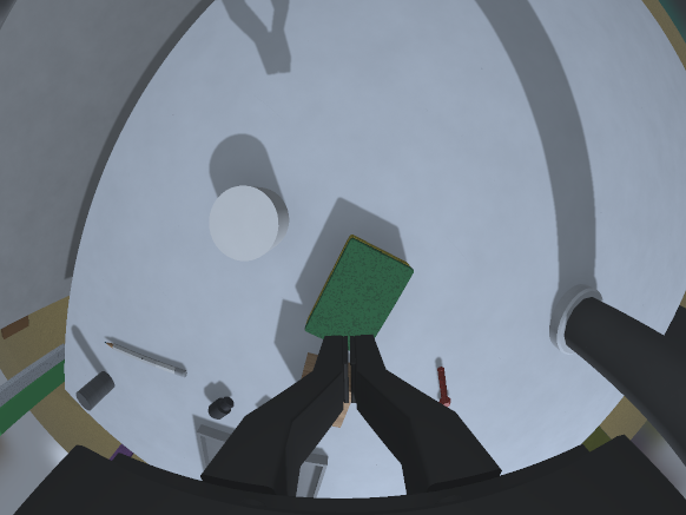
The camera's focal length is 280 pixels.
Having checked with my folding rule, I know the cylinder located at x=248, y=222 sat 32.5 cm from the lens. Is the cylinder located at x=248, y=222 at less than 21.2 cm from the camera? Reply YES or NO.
NO

